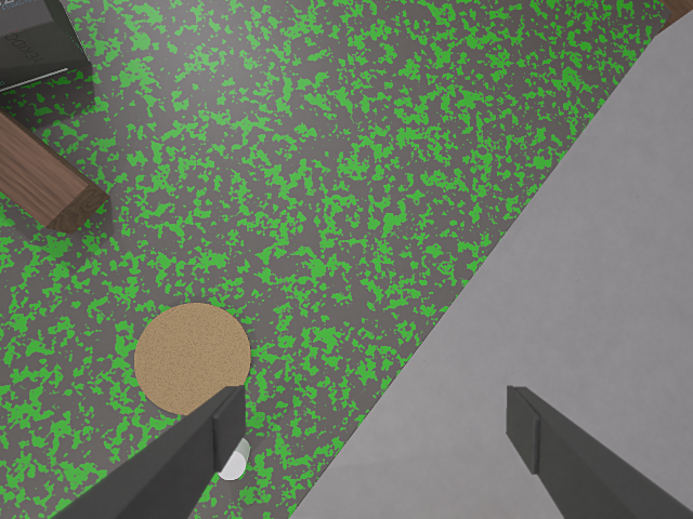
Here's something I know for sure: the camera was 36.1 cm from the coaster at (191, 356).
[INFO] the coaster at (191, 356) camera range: 36.1 cm
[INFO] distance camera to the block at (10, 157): 32.4 cm
